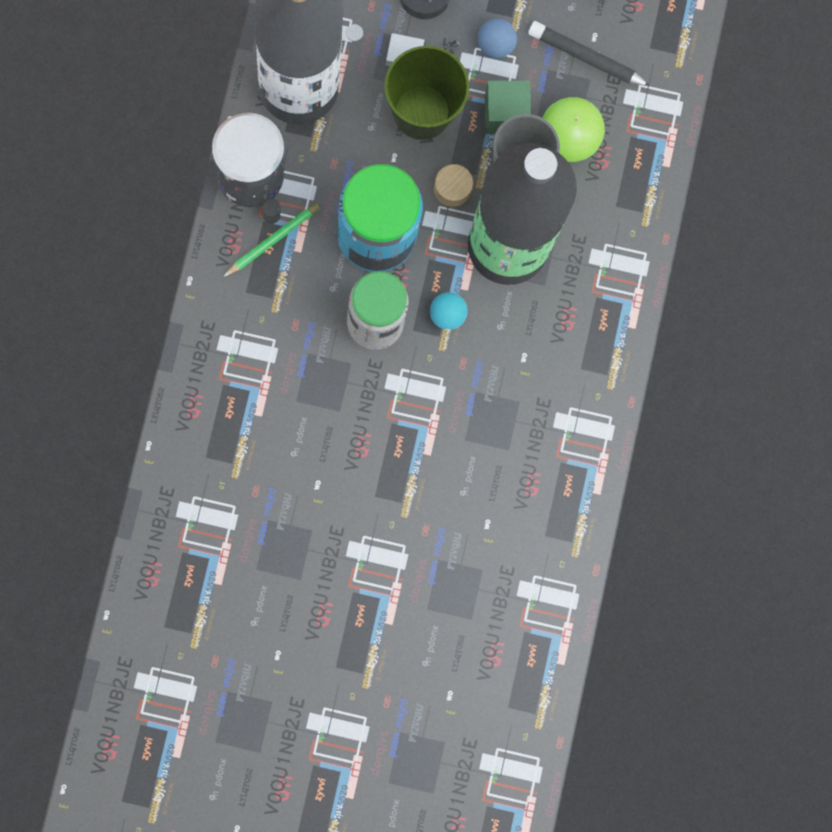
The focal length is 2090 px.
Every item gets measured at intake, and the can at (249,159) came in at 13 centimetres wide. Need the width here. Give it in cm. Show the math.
True size = 13.0 cm (from the question)
Answer: 13.0 cm
